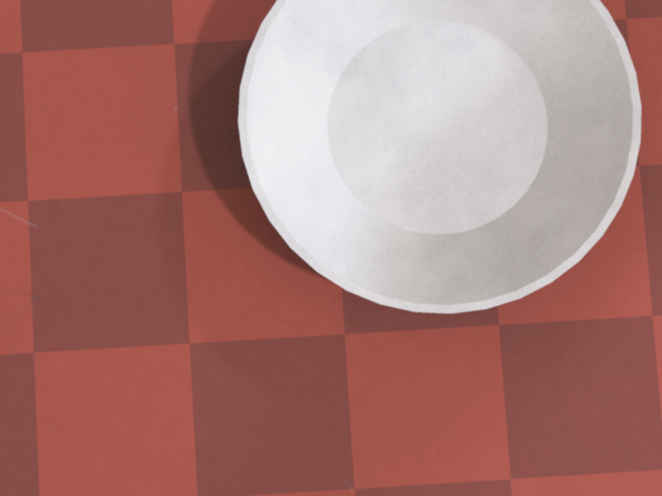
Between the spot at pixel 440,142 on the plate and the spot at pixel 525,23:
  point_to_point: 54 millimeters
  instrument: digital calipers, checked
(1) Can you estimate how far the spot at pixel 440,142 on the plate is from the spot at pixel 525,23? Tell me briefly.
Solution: Using the given value, 54 millimeters.
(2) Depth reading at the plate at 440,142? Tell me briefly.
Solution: 865 millimeters.
